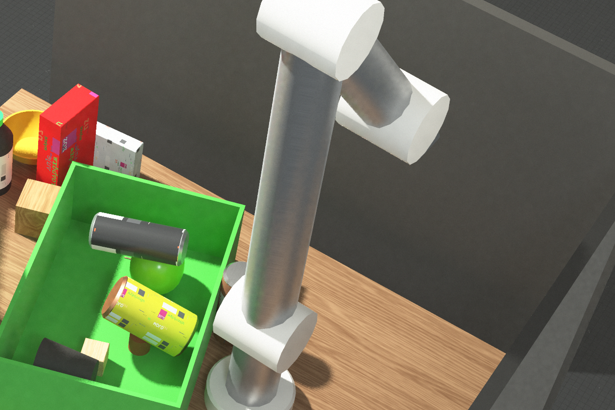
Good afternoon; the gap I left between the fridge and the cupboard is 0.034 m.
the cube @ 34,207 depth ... 2.4 m.
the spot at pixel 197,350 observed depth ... 2.2 m.
